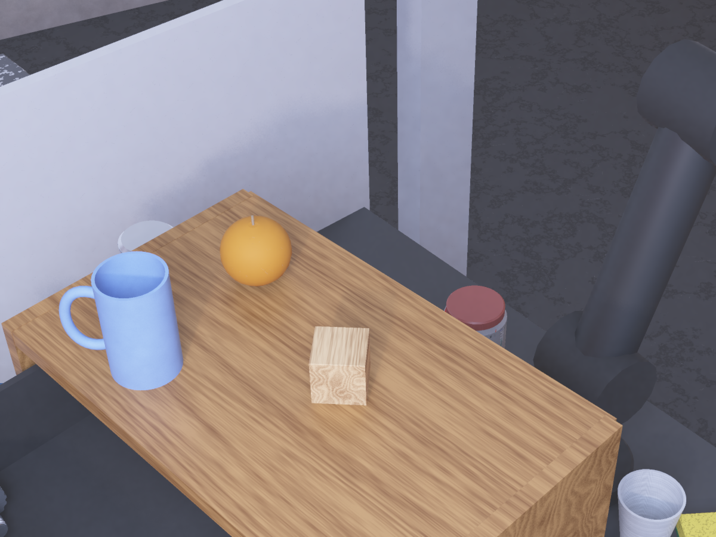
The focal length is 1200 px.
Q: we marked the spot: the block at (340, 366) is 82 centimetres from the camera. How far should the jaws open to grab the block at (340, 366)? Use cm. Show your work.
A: Depth ~ 82.0 cm (from the question)
Edges: (309, 364), (370, 366)
Size in pixels = sqrt((370 - 309)**2 + (366 - 364)**2) = 61 px
True size = depth * size in pixels / focal length = 82.0 * 61 / 1200 = 4.2 cm
